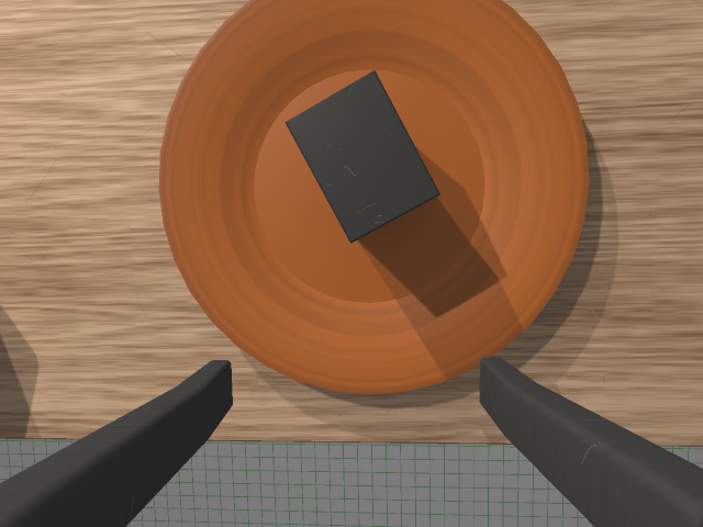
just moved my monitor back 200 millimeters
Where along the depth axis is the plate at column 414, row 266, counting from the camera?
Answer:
244 millimeters
